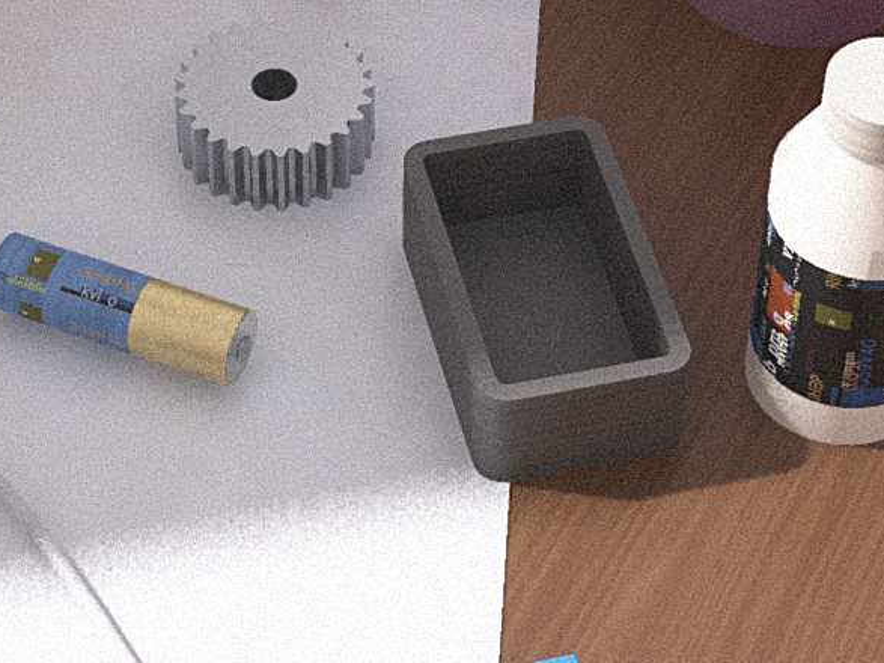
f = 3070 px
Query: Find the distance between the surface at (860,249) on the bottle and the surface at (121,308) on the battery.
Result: 7.6 inches.
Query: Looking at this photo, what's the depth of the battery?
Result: 31.4 inches.
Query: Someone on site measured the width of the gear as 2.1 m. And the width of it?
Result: About 2.1 inches, going by the photo. Is 2.1 m a typo?
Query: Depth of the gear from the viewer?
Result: 33.2 inches.
